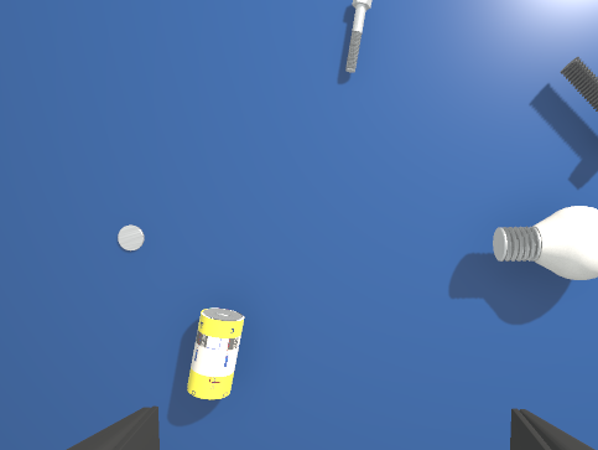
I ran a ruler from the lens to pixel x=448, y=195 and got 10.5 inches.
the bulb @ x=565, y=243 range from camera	8.8 inches
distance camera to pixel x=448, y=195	10.5 inches
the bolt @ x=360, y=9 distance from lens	10.3 inches
